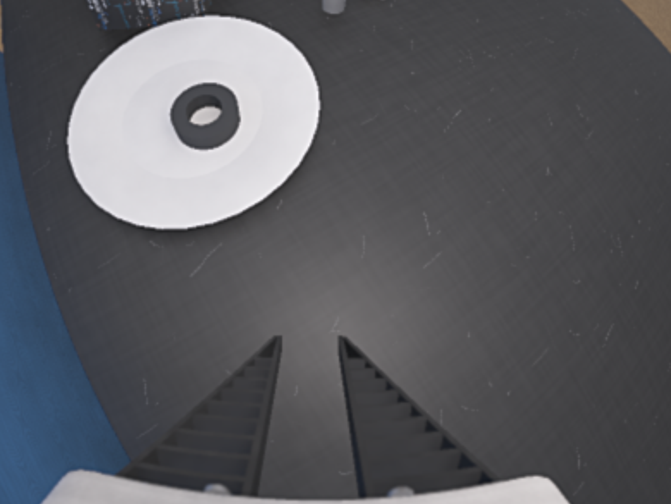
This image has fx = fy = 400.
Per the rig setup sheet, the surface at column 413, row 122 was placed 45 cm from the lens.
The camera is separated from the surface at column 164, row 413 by 33.4 cm.
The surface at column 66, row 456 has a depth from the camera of 41.8 cm.
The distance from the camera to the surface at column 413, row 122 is 45 cm.
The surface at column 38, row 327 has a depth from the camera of 53.4 cm.
